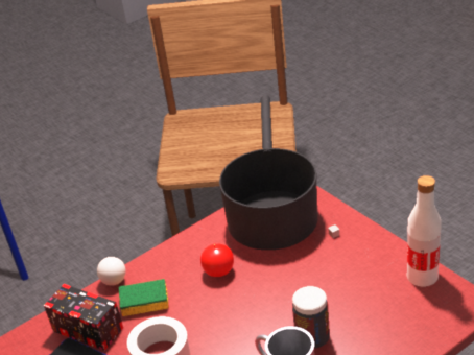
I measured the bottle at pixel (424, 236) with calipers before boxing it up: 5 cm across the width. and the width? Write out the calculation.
Actual size: about 5.0 cm (as stated)
There's nothing to calculate: the width is 5.0 cm.
